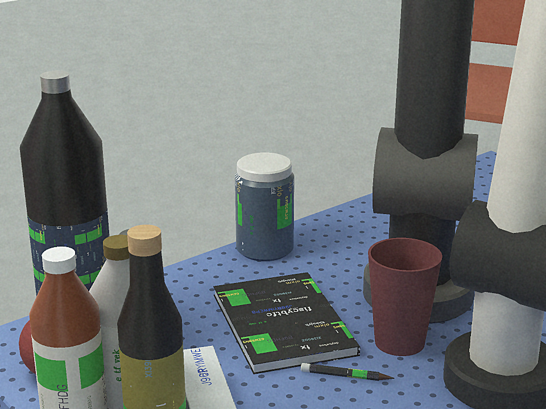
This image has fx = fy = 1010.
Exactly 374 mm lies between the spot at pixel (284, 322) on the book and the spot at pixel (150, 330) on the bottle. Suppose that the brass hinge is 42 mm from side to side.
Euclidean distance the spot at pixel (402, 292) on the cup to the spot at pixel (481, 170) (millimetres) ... 759
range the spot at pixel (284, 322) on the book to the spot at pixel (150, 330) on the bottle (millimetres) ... 374
